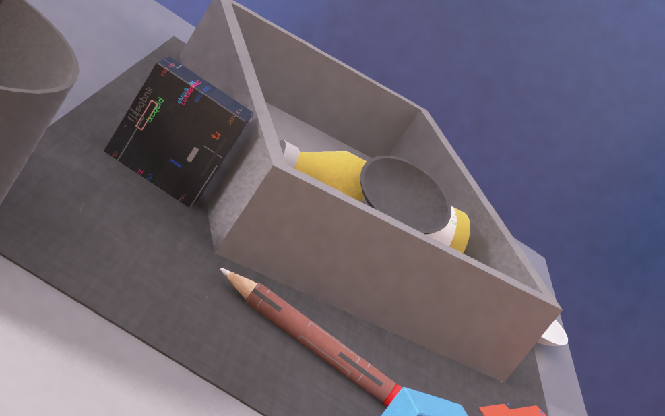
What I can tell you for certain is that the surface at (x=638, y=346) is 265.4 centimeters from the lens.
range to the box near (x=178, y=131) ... 58.3 centimeters
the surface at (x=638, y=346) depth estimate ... 265.4 centimeters
